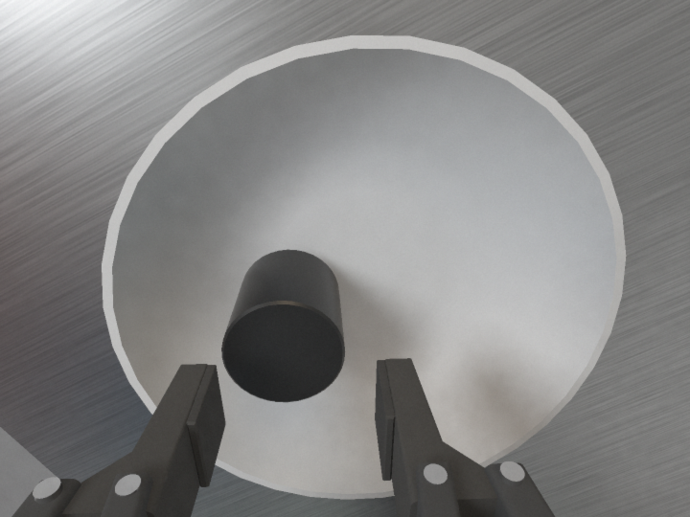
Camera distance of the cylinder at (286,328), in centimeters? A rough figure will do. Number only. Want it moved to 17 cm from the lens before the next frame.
13
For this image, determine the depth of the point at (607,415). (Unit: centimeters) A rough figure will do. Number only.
22
